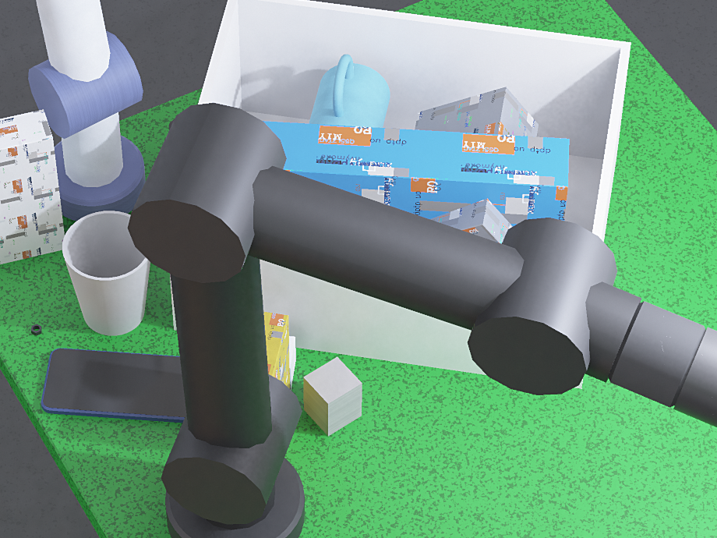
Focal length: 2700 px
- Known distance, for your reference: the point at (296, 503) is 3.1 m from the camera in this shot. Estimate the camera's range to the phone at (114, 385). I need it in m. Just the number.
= 3.2
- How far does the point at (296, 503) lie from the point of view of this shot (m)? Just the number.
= 3.1
